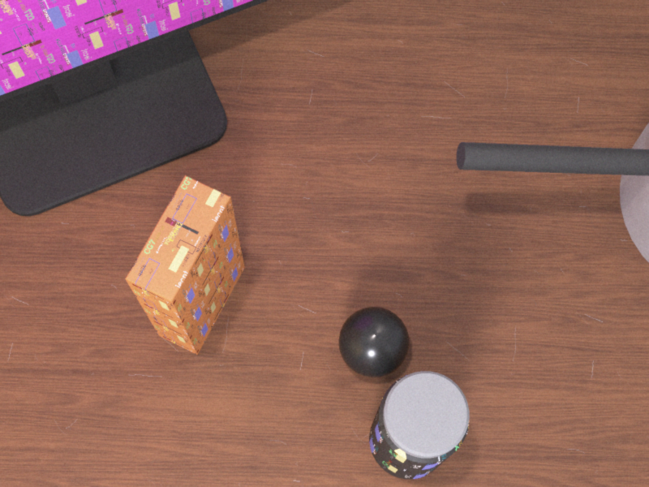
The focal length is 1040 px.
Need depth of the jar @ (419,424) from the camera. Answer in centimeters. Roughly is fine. approx. 74 cm
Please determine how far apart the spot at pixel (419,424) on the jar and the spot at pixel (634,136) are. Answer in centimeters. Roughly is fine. approx. 40 cm
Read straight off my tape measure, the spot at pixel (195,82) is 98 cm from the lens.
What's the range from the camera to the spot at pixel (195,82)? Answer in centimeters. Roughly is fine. 98 cm
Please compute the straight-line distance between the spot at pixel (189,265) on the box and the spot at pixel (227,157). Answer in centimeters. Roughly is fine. approx. 24 cm
